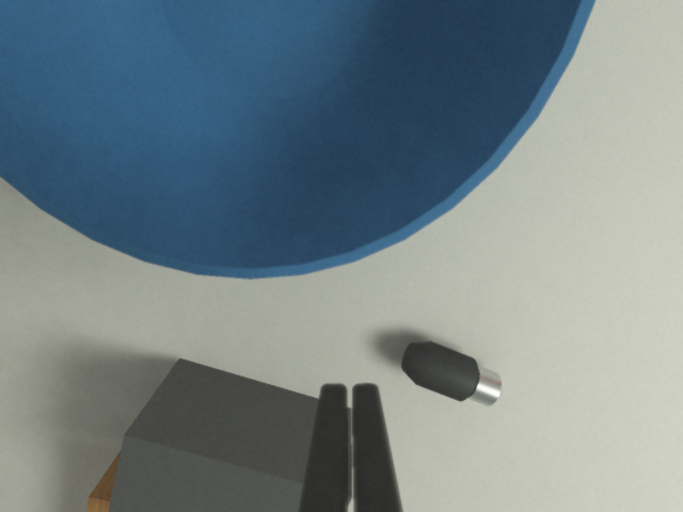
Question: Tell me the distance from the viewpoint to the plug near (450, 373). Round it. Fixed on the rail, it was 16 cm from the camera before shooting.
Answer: 16 cm

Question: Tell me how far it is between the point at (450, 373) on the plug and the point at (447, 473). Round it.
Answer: about 7 cm

